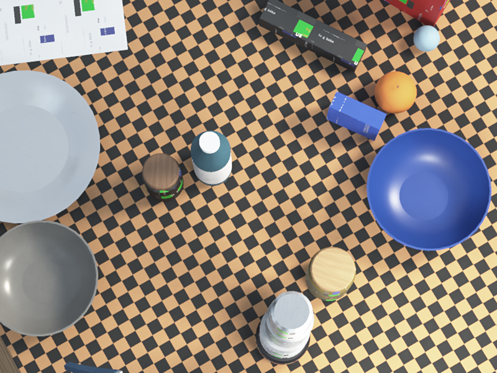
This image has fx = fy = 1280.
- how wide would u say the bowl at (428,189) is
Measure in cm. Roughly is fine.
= 19
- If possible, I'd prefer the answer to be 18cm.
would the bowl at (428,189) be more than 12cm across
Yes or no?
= yes
